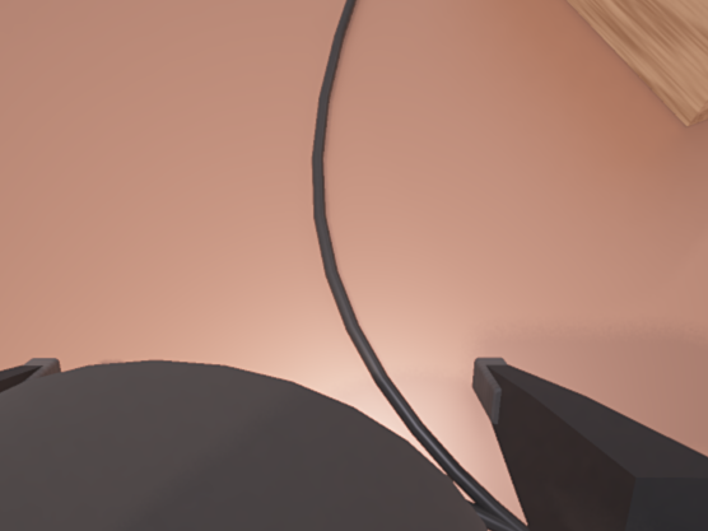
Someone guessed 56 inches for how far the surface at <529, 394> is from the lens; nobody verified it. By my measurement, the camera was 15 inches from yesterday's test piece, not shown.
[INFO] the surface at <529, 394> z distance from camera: 3.7 inches
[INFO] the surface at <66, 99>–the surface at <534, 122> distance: 6.9 inches
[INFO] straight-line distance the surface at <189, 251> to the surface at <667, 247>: 5.6 inches
